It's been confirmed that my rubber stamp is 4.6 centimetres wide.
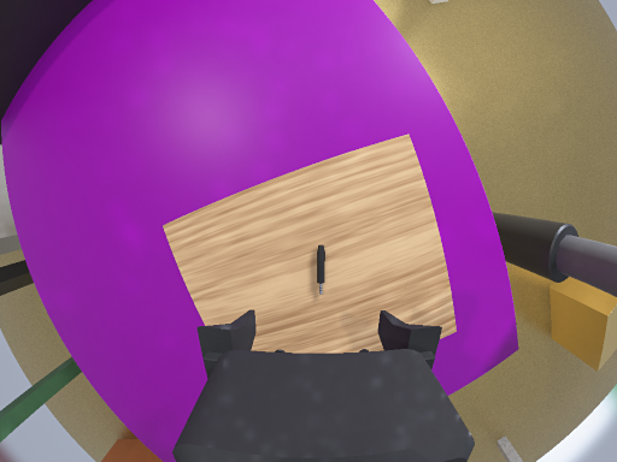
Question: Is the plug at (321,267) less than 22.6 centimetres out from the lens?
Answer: no

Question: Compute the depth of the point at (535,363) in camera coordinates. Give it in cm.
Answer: 126.5

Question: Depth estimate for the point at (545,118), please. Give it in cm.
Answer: 103

